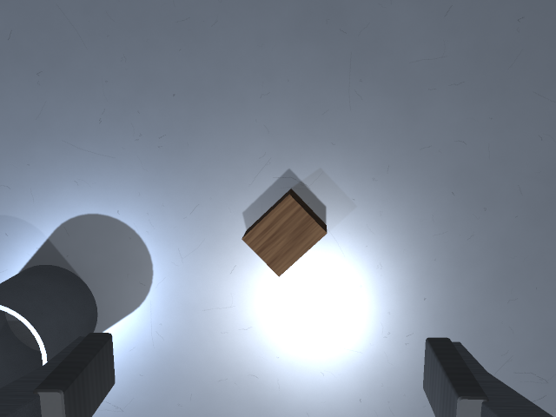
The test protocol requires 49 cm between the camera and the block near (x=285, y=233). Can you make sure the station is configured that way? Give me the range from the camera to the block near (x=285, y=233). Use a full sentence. The depth of the block near (x=285, y=233) is 35.4 cm.
